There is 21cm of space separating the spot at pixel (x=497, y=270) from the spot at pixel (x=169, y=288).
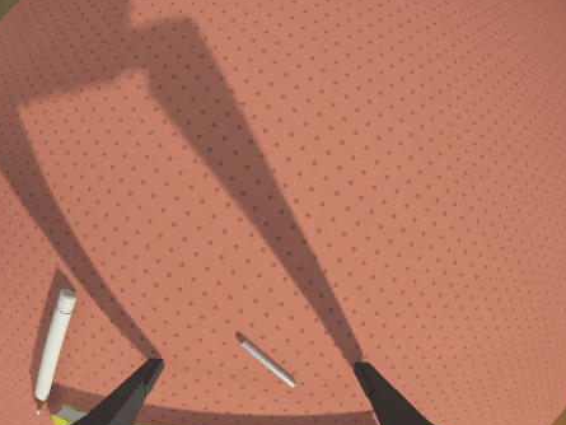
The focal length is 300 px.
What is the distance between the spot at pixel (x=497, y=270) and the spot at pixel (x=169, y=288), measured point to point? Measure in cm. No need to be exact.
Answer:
It's 21cm, as stated.
